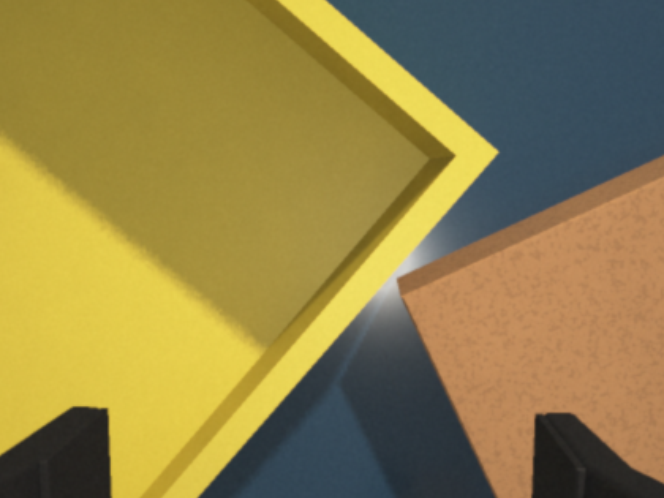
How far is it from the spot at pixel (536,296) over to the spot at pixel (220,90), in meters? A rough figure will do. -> around 0.13 m
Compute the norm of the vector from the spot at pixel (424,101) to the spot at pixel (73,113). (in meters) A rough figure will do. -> around 0.14 m
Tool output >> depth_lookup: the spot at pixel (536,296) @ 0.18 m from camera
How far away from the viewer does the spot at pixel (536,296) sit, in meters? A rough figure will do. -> 0.18 m
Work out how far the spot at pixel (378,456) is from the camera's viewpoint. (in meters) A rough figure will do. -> around 0.22 m
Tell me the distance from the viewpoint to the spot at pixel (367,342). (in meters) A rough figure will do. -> around 0.22 m
